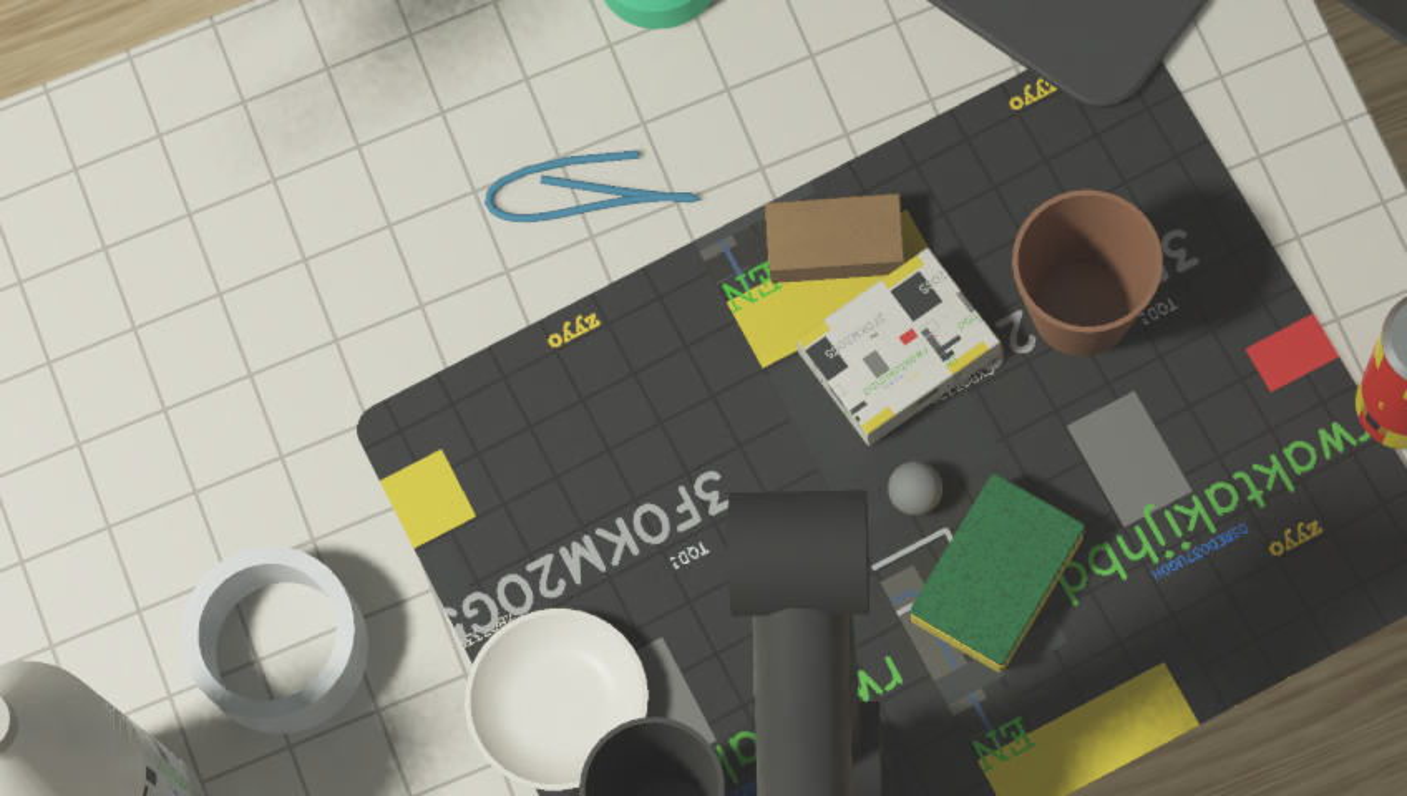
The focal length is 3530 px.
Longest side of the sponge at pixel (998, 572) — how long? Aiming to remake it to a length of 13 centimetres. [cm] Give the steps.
Depth ≈ 191.2 cm
Endpoints: (953, 646), (1040, 500)
Size in pixels = √((1040 - 953)² + (646 - 500)²) = 170 px
Real size = depth · size in pixels / focal length = 191.2 · 170 / 3530 = 9.2 cm
